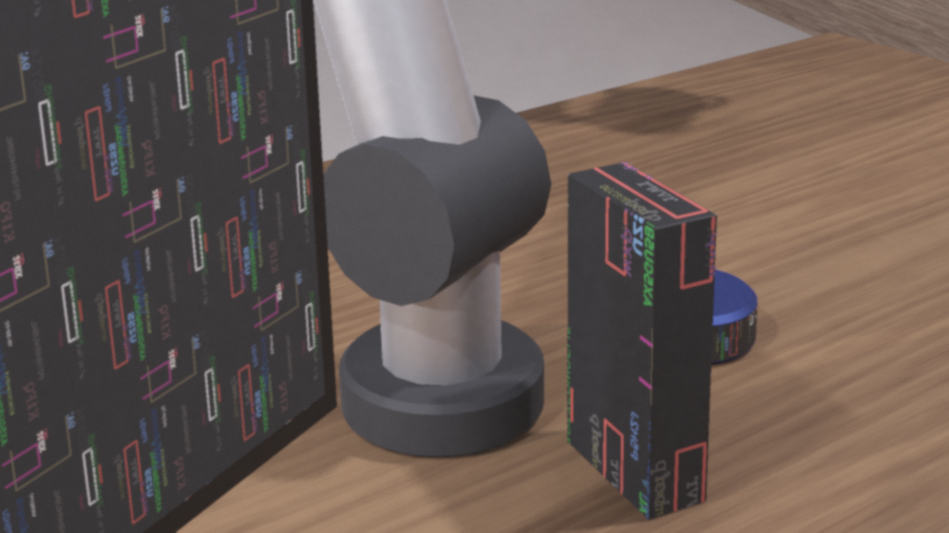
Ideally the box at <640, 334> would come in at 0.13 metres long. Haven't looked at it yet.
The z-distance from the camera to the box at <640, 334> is 0.71 metres.
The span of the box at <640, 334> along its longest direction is 0.18 metres.
